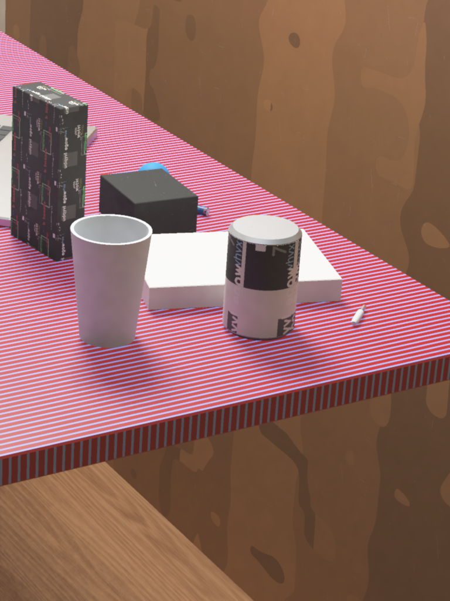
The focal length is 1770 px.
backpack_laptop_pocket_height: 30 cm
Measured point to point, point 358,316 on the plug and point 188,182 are 43 cm apart.
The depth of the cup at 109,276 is 170 cm.
